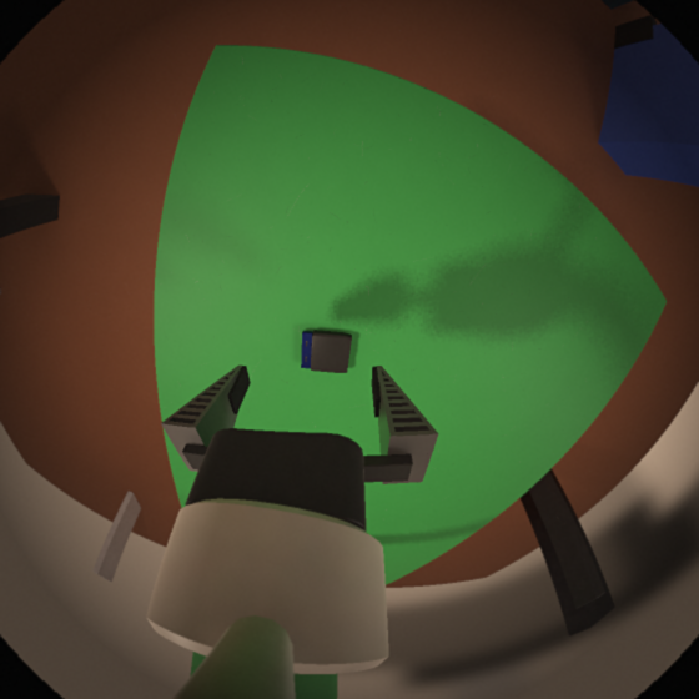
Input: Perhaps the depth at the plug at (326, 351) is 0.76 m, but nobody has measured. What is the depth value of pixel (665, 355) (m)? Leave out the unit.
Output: 1.232
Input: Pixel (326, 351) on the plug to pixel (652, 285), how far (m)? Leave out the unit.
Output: 0.416
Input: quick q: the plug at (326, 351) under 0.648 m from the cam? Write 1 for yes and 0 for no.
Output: 1
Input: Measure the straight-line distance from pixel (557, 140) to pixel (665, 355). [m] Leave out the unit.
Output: 2.041
